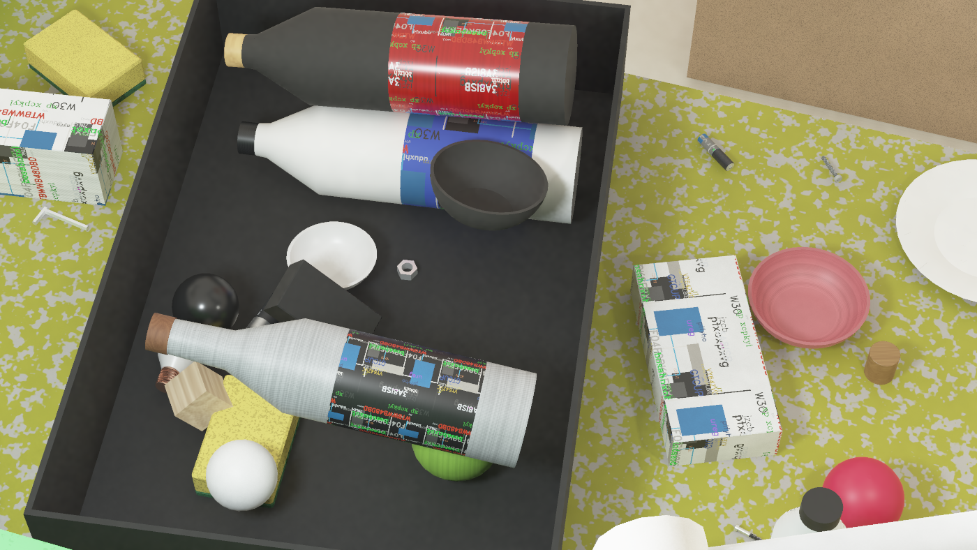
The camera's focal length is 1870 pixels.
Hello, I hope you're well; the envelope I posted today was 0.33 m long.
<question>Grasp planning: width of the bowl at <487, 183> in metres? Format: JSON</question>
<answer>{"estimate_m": 0.1}</answer>
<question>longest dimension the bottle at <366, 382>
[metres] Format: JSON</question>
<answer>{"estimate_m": 0.3}</answer>
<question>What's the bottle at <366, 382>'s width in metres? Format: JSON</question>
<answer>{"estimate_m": 0.07}</answer>
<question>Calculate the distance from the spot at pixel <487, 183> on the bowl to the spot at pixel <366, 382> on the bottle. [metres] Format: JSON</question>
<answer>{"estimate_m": 0.3}</answer>
